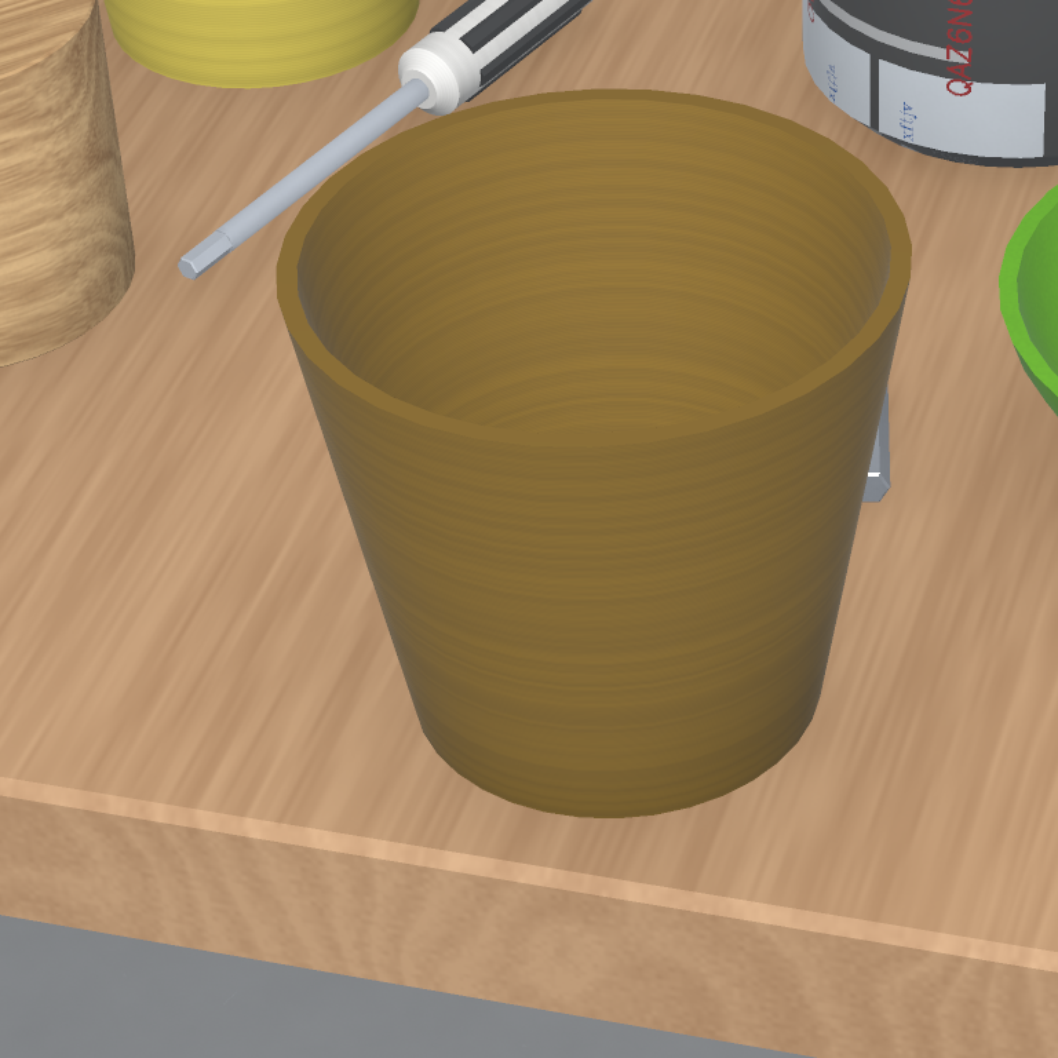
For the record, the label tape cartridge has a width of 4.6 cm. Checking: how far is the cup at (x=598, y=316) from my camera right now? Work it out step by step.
Real size ≈ 8.2 cm
Opposite edges: (355, 532), (895, 351)
Apparent size = √((895 − 355)² + (532 − 351)²) = 570 px
Focal length ≈ 3770 px
Depth = focal length × real size / apparent size = 3770 × 8.2 / 570 = 54.2 cm
